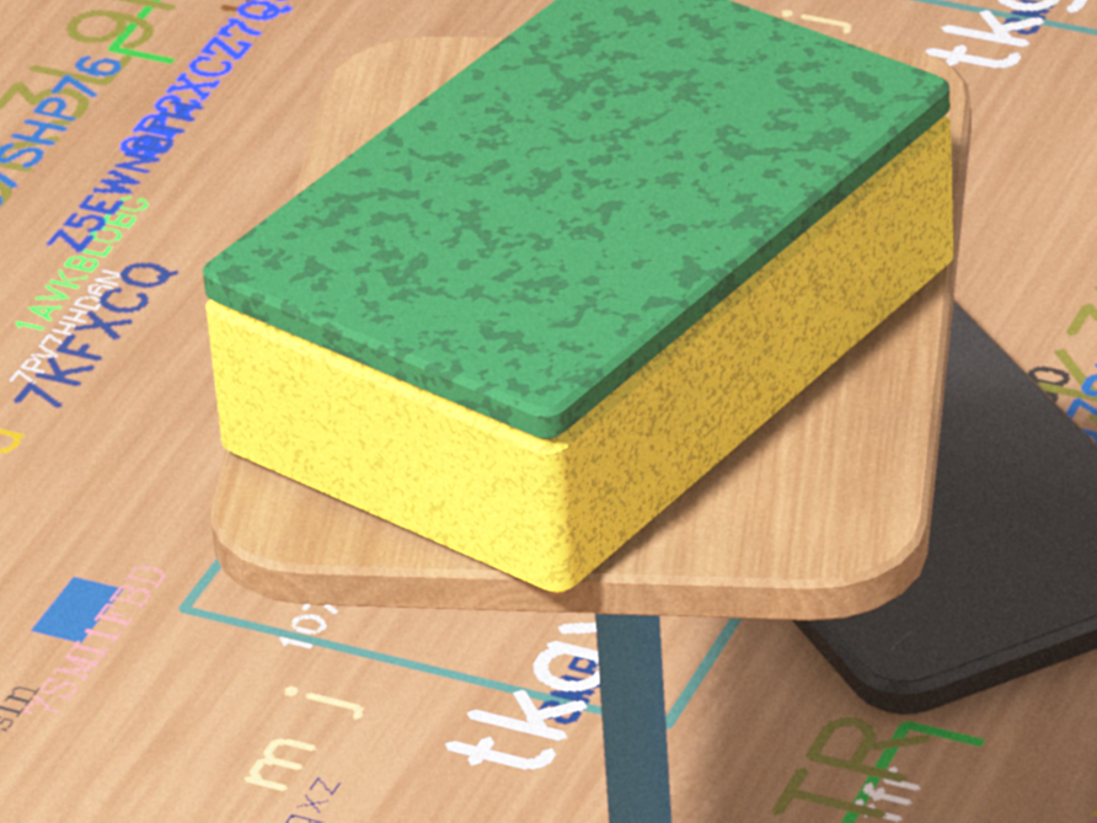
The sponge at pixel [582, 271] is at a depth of 88.5 centimetres.
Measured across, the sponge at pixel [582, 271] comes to 7.9 centimetres.
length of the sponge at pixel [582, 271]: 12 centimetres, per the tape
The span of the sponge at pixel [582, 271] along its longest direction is 12 centimetres.
